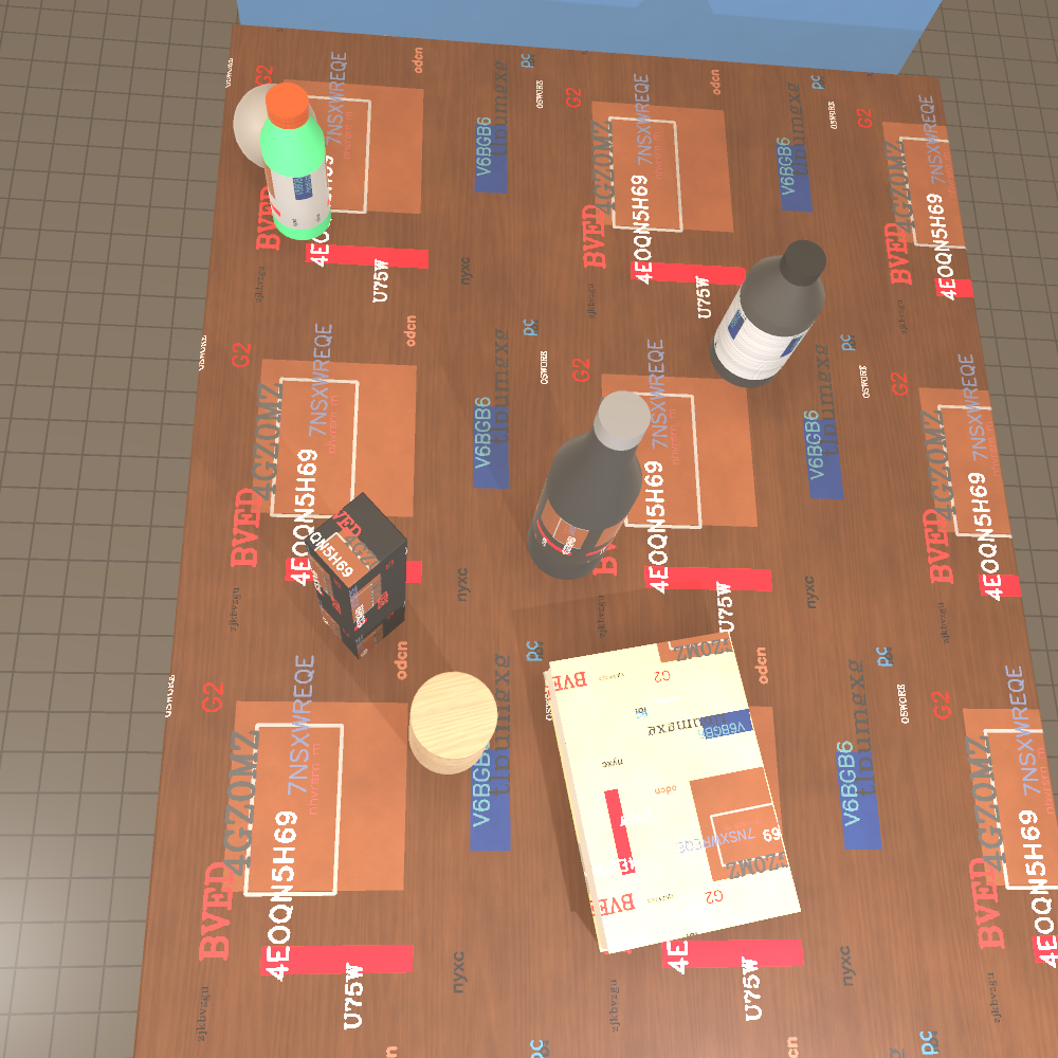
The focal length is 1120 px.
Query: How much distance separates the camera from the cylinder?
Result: 0.712m
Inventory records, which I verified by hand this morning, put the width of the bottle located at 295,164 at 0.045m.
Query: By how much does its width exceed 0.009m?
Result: 0.036m
